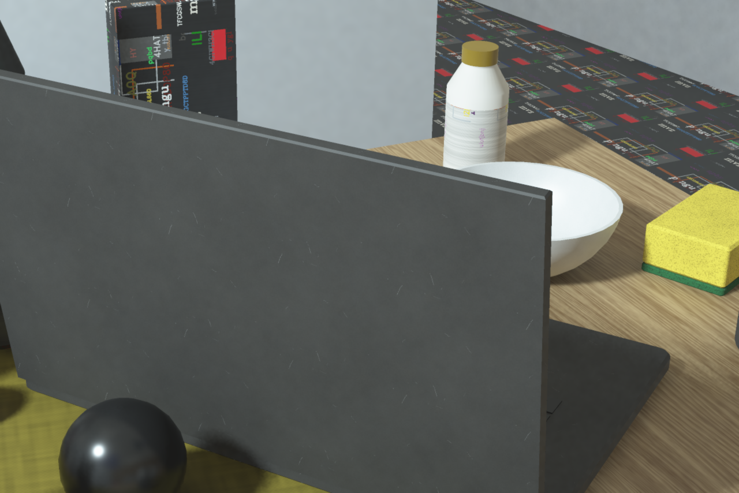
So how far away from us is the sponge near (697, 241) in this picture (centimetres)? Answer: 98.3cm or so.
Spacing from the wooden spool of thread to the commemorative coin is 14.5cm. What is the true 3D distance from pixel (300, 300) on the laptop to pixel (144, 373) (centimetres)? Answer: The distance is about 13.9cm.
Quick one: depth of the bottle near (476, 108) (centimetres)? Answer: About 112.8cm from the camera.
